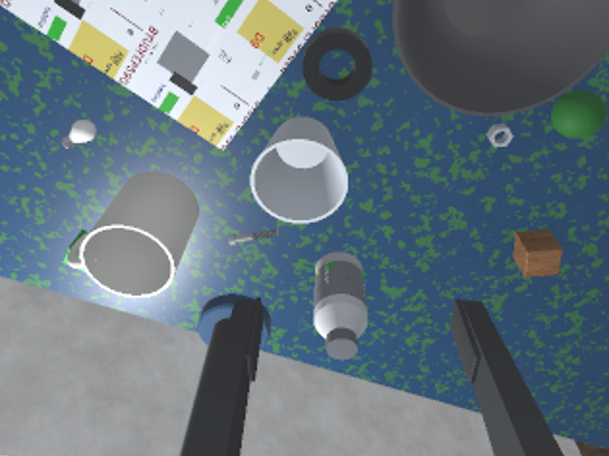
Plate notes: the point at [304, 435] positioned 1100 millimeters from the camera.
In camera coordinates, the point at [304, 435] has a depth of 1100 millimeters.
